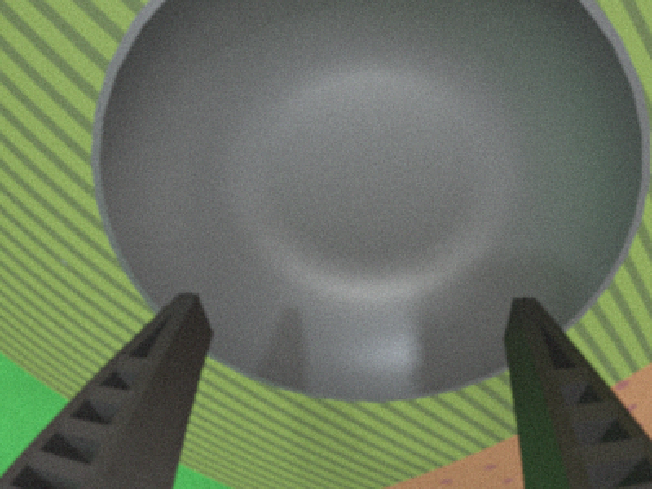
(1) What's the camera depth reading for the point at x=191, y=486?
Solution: 56.1 centimetres
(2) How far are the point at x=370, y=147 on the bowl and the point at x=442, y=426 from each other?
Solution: 17.8 centimetres
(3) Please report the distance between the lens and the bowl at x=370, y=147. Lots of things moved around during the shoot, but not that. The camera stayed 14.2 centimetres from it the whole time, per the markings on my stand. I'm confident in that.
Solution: 14.2 centimetres
